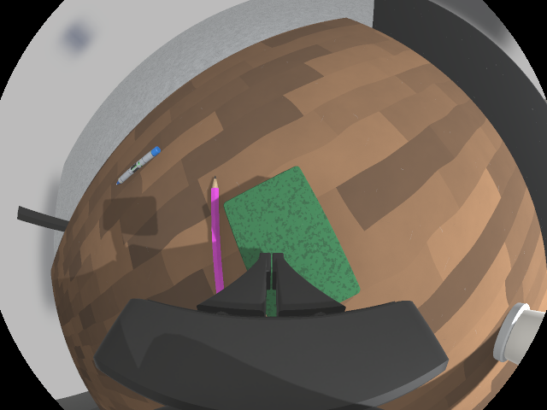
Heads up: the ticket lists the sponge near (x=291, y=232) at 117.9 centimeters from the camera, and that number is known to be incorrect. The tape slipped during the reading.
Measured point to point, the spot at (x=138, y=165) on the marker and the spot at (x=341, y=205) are 29 centimeters apart.
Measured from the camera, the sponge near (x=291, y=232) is 12.2 centimeters away.
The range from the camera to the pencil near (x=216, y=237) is 16.7 centimeters.
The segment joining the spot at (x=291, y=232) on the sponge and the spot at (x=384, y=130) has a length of 15.4 centimeters.
